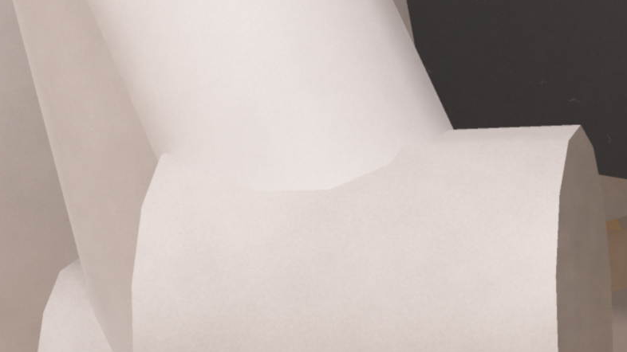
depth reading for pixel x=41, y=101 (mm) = 837
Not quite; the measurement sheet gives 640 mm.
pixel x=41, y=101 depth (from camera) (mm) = 640
